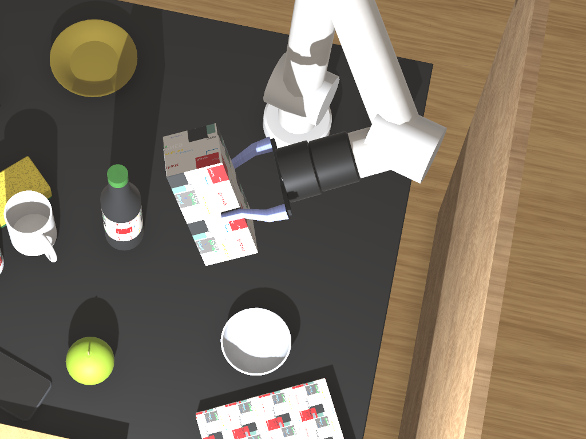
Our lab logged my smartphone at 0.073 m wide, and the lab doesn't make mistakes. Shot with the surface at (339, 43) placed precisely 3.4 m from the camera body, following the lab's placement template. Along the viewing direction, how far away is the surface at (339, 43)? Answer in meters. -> 3.4 m
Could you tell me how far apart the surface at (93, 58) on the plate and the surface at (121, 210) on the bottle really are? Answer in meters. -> 0.4 m
